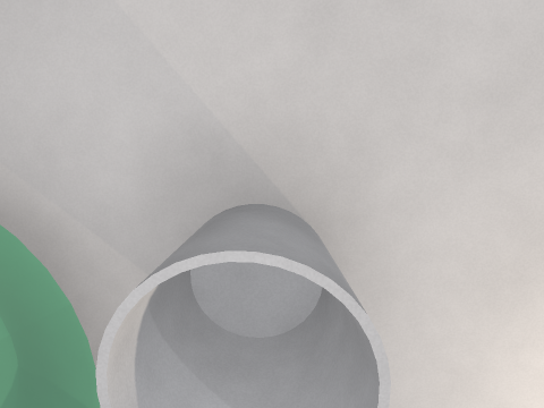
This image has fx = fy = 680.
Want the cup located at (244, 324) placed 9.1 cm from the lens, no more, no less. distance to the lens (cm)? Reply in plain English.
The distance between the lens and the cup located at (244, 324) is 26 centimeters.
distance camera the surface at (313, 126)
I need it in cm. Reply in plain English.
The depth of the surface at (313, 126) is 24 centimeters.
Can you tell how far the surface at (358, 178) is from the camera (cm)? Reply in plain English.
The distance between the lens and the surface at (358, 178) is 24.5 centimeters.
